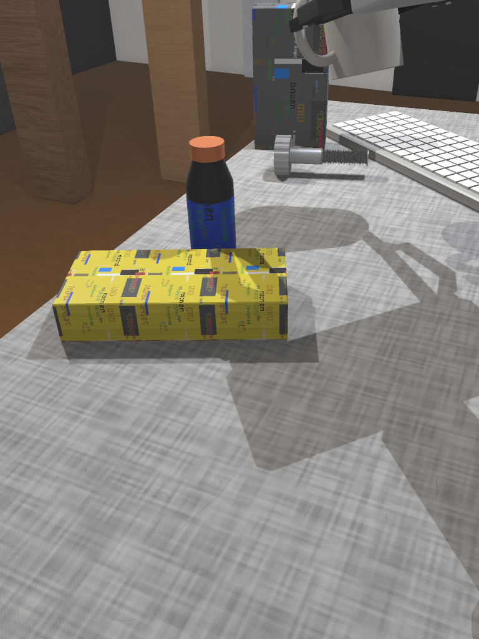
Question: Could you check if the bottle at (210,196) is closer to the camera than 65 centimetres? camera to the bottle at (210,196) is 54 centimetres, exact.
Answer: yes

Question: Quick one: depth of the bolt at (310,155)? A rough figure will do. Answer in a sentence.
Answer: The bolt at (310,155) has a depth from the camera of 75 centimetres.

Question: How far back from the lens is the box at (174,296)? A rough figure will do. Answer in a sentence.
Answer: The z-distance from the camera to the box at (174,296) is 49 centimetres.

